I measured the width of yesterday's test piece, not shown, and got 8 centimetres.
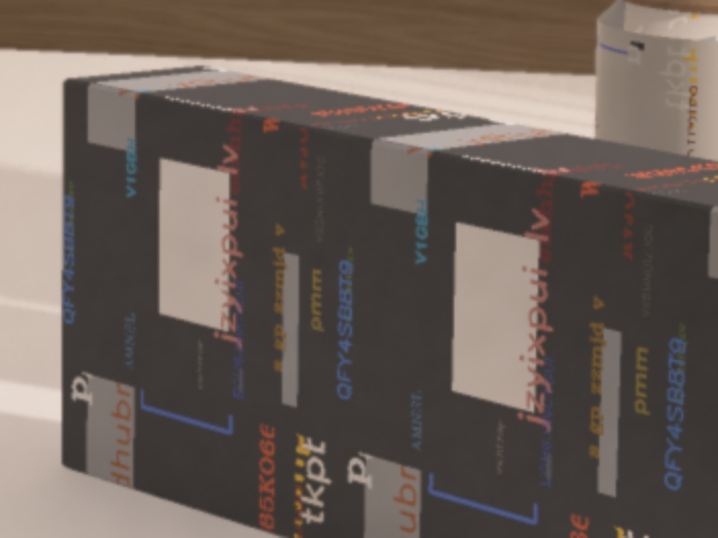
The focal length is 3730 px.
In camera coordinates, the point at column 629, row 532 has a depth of 68.5 centimetres.
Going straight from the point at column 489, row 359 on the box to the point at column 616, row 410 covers 3.4 centimetres.
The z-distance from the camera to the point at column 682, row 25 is 79.3 centimetres.
